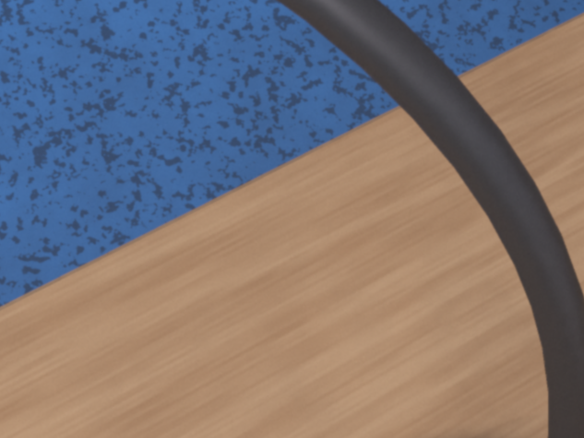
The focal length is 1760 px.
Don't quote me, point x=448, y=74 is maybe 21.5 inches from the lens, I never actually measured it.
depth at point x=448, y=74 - 12.8 inches
